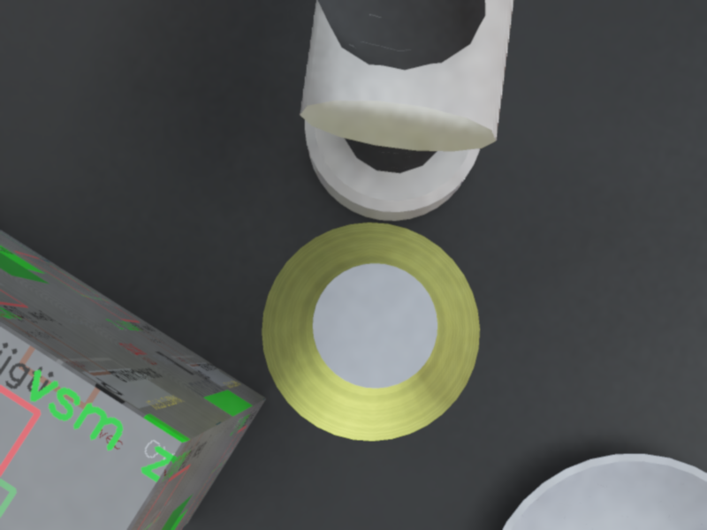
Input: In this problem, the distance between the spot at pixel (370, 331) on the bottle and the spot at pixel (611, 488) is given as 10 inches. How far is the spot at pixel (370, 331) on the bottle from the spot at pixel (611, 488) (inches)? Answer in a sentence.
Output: The vector from the spot at pixel (370, 331) on the bottle to the spot at pixel (611, 488) has a length of 10 inches.
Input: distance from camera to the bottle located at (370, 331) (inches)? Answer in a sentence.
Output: The bottle located at (370, 331) has a depth from the camera of 10.8 inches.
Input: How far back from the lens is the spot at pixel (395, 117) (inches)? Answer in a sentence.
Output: The z-distance from the camera to the spot at pixel (395, 117) is 12.3 inches.
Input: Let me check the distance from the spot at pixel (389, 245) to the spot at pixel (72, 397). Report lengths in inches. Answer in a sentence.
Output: From the spot at pixel (389, 245) to the spot at pixel (72, 397) it is 4.6 inches.
